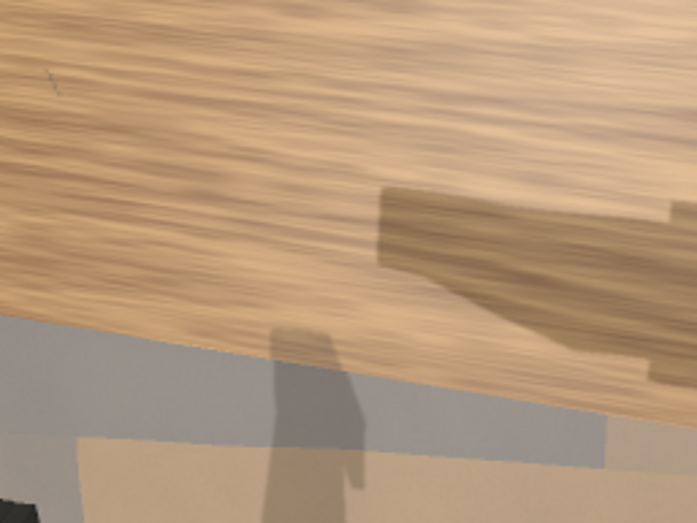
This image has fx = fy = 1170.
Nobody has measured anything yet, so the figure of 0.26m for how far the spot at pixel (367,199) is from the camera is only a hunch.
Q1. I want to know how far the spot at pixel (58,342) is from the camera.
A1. ~0.22m

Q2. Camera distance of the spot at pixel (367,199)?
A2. ~0.19m

